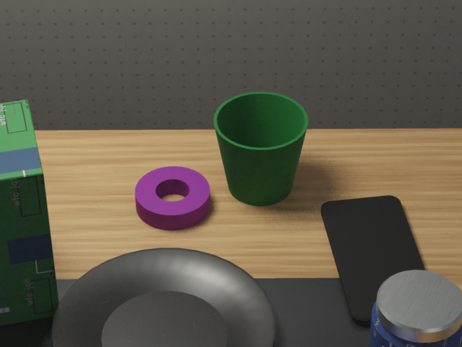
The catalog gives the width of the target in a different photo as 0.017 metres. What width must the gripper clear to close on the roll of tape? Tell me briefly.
Probably around 0.069 metres.
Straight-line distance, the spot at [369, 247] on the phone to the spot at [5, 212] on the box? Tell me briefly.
Just about 0.337 metres.
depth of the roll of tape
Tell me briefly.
Somewhere near 1.281 metres.
